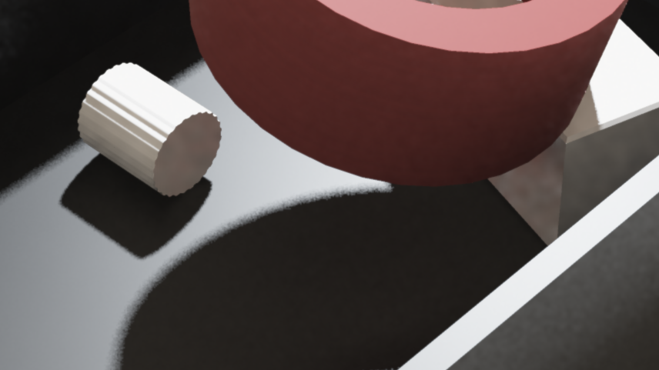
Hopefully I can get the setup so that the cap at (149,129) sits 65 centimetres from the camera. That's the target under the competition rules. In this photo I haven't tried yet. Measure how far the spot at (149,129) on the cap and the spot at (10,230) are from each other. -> 4 centimetres
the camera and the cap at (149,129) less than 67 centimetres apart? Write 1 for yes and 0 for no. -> 1
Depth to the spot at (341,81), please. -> 50 centimetres
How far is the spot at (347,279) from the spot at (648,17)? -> 14 centimetres
